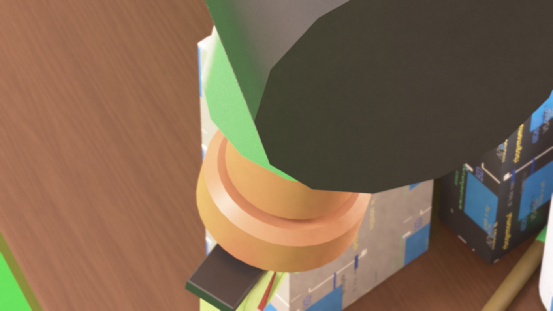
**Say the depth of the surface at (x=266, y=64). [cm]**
67.3 centimeters

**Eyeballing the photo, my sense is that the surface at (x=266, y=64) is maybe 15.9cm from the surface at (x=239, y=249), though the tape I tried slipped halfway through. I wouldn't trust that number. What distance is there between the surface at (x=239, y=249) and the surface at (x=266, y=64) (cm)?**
15.6 centimeters

